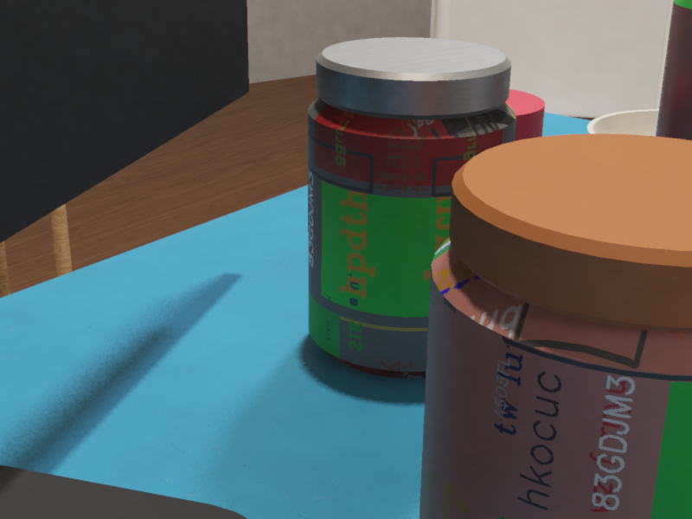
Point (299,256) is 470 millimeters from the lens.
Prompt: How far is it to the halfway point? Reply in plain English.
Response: Going by the figure you gave, it's 235 millimeters.

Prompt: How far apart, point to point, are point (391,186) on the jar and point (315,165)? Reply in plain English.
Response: Straight line: 33 millimeters.

